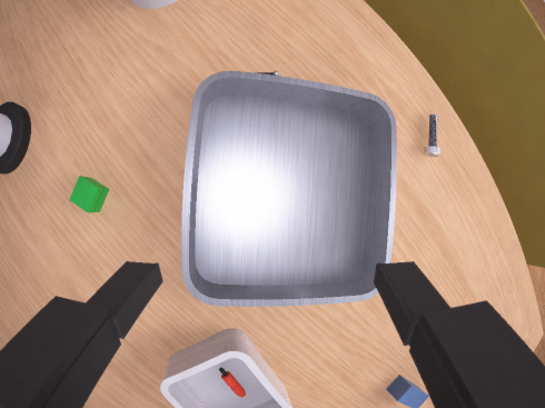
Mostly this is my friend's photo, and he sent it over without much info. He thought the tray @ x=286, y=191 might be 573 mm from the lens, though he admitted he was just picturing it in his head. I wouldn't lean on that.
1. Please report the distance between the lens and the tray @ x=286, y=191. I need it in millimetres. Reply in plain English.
Close to 279 mm.
